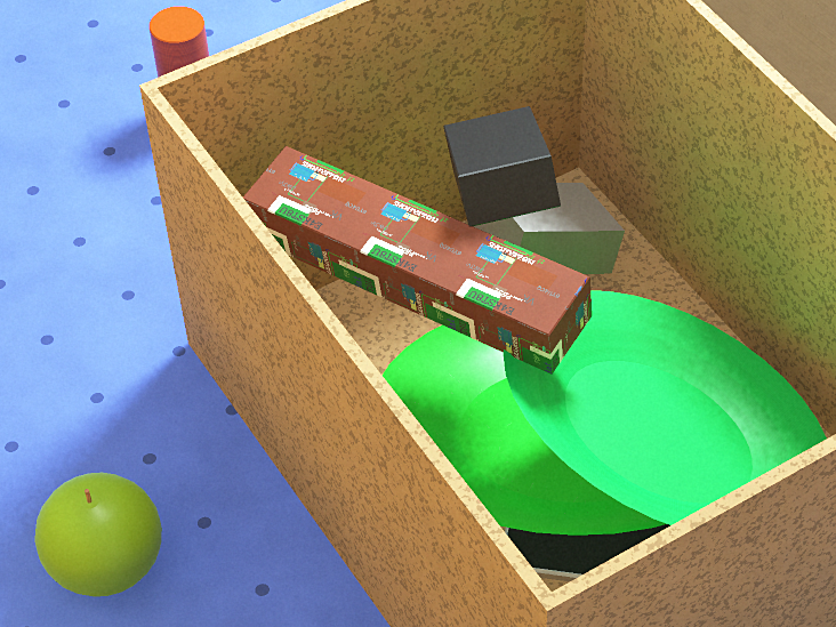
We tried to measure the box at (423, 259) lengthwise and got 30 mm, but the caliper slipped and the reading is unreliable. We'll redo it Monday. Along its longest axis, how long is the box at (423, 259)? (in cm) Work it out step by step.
Depth ≈ 109.3 cm
Opposite edges: (254, 183), (581, 330)
Apparent span = √((581 − 254)² + (330 − 183)²) = 359 px
Focal length ≈ 2000 px
Real span = depth × apparent span / focal length = 109.3 × 359 / 2000 = 19.6 cm
